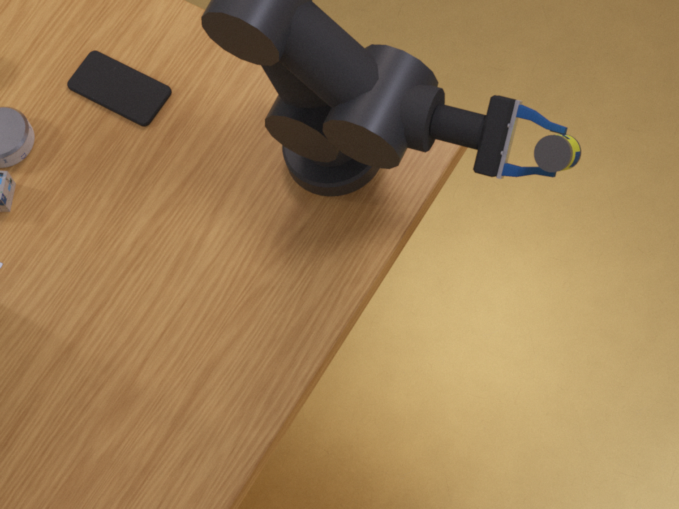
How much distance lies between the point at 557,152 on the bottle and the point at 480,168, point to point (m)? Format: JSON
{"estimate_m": 0.11}
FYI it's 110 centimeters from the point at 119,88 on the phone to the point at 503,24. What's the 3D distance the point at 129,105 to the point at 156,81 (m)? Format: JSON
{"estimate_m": 0.05}
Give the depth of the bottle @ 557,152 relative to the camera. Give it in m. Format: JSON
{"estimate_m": 2.05}
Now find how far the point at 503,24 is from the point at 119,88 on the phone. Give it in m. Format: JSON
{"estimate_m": 1.1}
